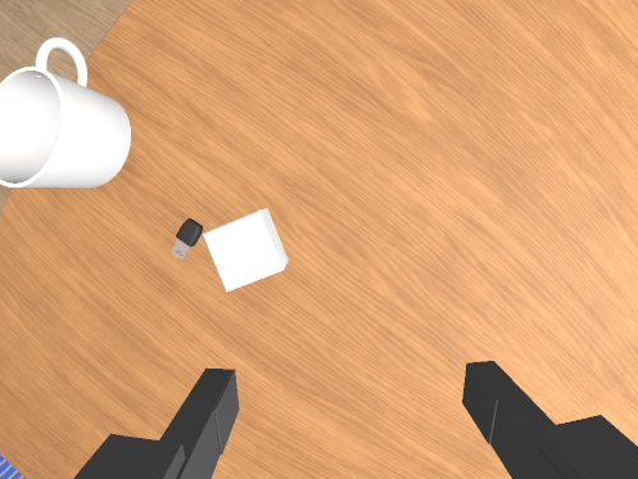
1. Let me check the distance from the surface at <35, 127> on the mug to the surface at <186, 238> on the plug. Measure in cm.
I'd say 17.6 cm.
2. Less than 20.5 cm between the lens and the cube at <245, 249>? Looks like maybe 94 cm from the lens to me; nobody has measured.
no
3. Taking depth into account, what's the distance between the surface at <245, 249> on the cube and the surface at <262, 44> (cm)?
It comes to 17.8 cm.
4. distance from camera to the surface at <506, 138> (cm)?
It's 32.7 cm away.
